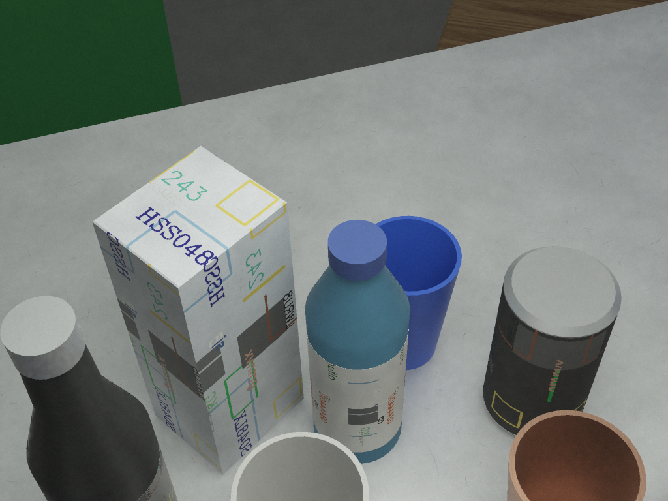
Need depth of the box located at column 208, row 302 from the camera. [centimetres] 45.7cm
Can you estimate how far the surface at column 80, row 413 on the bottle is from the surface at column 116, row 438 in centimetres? 2.7cm
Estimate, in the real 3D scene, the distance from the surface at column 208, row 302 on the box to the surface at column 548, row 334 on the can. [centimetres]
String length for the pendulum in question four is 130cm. 18.7cm
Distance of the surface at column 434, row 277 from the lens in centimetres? 60.8cm
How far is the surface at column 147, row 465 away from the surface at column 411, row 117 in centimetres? 44.9cm
